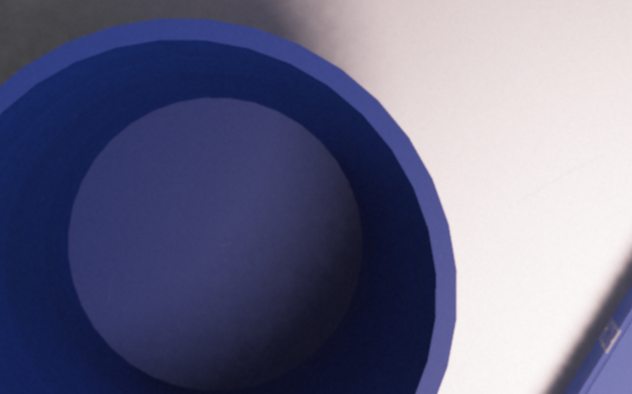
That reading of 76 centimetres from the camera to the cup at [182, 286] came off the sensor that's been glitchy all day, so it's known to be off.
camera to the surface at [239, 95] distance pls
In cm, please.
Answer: The surface at [239, 95] sits about 56.3 centimetres away.
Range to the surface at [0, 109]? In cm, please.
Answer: Roughly 49 centimetres from the viewpoint.
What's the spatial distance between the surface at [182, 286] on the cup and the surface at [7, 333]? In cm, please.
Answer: I get 5.1 centimetres.
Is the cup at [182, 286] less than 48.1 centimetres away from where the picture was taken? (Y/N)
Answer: N.
